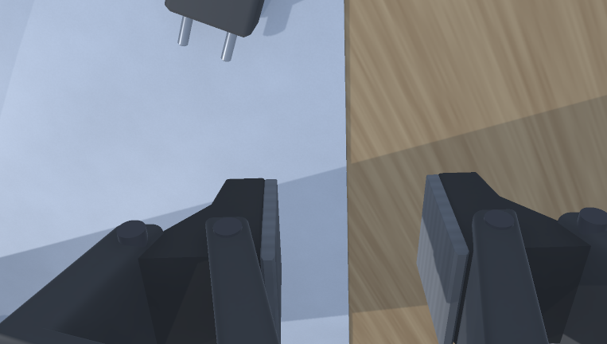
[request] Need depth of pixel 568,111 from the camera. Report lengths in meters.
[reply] 0.242
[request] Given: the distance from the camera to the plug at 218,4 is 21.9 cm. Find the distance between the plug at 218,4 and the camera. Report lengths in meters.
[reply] 0.219
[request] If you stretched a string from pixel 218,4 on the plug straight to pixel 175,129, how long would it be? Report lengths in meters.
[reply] 0.079
